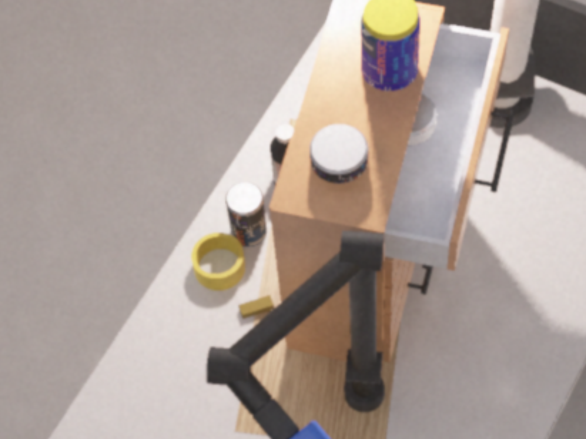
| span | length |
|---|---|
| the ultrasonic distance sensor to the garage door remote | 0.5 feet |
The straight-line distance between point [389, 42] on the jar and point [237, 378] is 1.7 feet.
